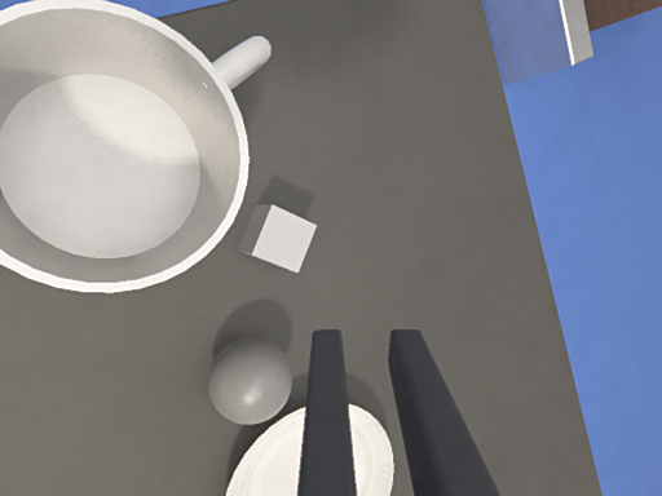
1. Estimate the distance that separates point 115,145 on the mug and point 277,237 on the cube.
Around 8.6 cm.
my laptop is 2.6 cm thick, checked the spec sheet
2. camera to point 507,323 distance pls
Around 34.3 cm.
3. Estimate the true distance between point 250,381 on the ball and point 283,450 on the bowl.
Around 7.7 cm.
